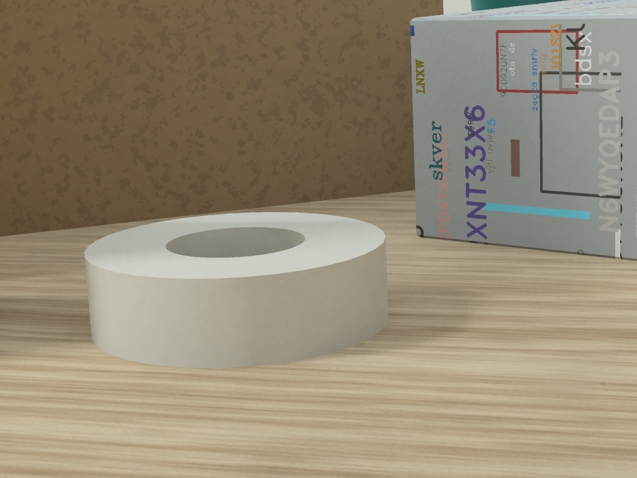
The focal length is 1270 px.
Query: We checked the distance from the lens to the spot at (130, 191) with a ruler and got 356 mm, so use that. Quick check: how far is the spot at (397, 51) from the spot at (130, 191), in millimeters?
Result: 90
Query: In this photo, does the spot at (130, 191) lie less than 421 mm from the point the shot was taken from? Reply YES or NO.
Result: YES
